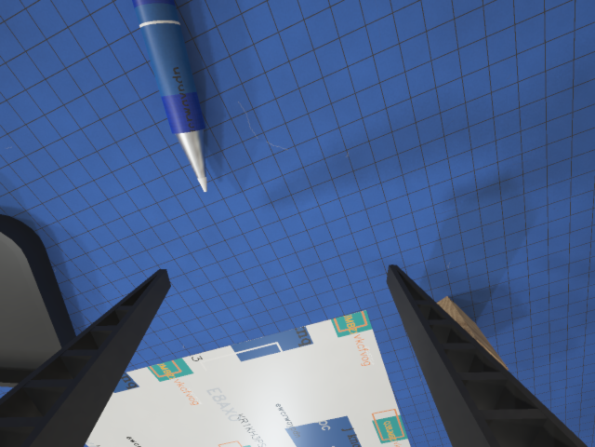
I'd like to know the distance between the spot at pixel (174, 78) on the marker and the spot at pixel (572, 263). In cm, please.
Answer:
~25.3 cm
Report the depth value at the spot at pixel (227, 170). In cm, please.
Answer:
~15.7 cm
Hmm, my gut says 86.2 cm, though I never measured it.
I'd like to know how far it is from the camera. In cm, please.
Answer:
~15.7 cm
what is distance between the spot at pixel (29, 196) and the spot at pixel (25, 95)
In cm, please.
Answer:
~5.7 cm
